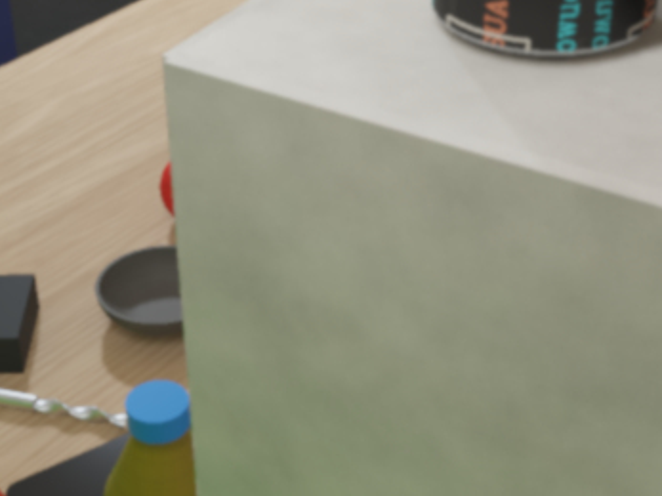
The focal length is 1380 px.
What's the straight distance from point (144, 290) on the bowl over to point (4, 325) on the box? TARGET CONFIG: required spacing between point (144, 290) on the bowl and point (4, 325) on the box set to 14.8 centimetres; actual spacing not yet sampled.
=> Roughly 11.7 centimetres.
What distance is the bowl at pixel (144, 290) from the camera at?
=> Roughly 102 centimetres.
